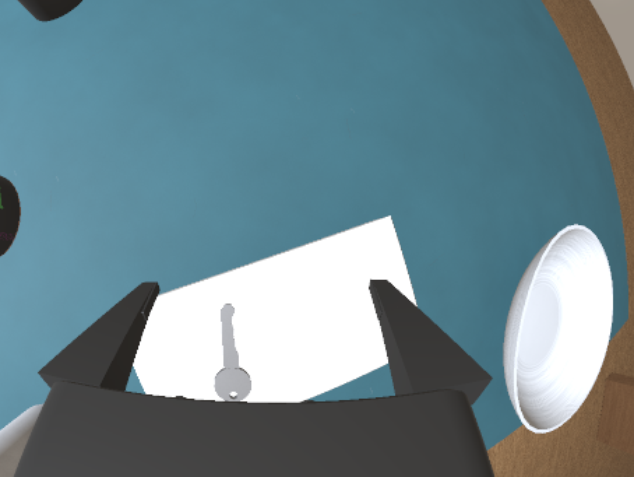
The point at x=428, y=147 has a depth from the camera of 20.7 cm.
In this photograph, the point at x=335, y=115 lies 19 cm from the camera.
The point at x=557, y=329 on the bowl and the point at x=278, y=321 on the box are 25.8 cm apart.
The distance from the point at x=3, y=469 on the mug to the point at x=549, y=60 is 54.5 cm.
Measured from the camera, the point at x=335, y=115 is 19 cm away.
